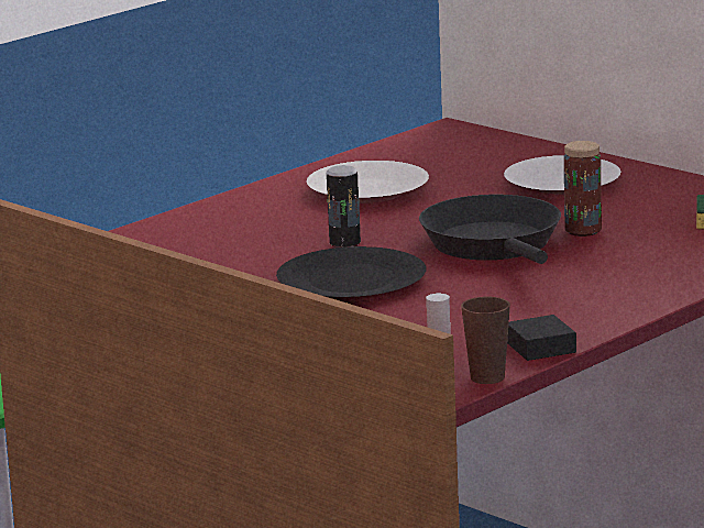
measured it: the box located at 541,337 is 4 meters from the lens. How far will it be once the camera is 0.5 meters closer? It works out to 3.5 meters.
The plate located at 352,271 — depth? That's 4.41 meters.
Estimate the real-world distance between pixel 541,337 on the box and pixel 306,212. It comes to 0.83 meters.
